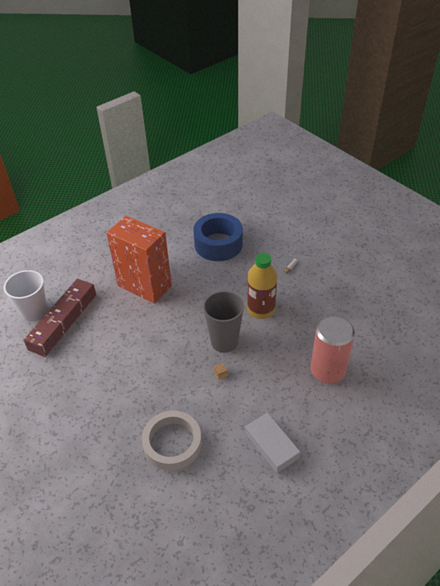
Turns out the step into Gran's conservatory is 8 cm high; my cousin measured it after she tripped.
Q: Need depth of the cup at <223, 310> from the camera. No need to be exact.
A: ~115 cm
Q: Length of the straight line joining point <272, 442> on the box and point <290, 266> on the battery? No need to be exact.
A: ~44 cm
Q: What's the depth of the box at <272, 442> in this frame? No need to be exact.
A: ~99 cm
